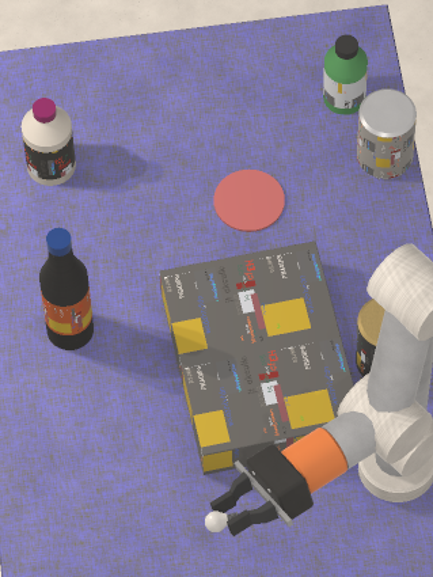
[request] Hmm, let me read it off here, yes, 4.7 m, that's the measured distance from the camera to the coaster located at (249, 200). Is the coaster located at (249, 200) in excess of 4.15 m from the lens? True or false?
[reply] True.
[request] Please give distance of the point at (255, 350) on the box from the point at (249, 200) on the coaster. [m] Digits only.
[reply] 0.32
